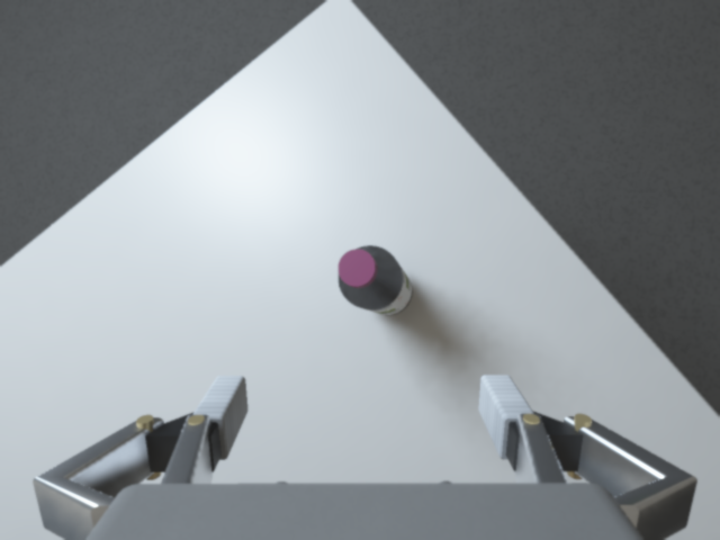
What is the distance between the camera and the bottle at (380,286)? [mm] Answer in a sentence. The depth is 372 mm.
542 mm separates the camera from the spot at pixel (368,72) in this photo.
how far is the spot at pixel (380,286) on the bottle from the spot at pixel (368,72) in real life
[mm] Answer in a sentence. I get 322 mm.
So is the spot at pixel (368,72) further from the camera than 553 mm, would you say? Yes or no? No
